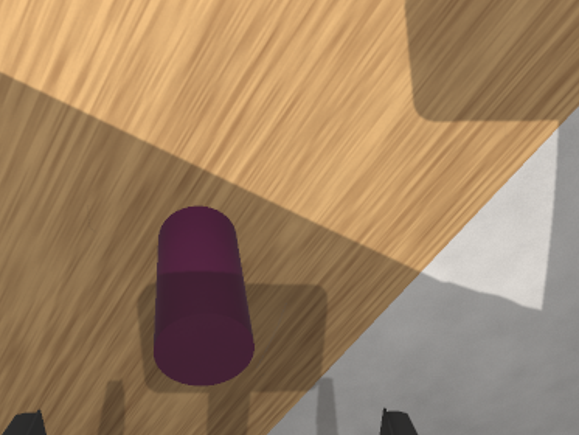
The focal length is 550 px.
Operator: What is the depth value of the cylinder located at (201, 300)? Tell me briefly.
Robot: Estimated at 15.9 cm.
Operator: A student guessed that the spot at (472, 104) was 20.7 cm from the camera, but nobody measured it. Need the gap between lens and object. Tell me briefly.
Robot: It's 20.3 cm away.
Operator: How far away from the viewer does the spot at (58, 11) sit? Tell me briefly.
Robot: Depth: 16.4 cm.
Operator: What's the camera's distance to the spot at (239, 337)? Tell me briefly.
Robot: I'd say 16.1 cm.
